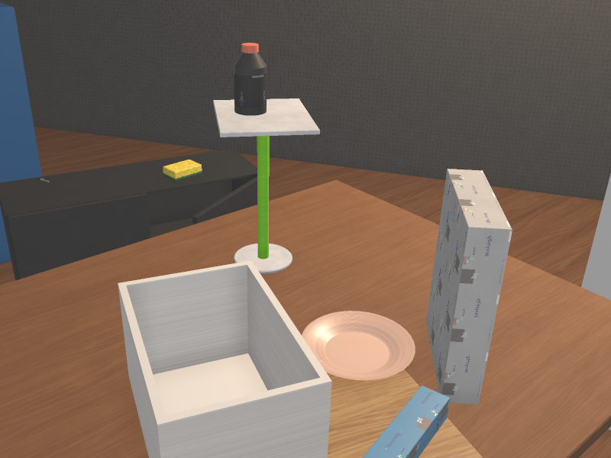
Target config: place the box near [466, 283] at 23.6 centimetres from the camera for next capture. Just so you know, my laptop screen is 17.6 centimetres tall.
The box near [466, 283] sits 86.6 centimetres from the camera.
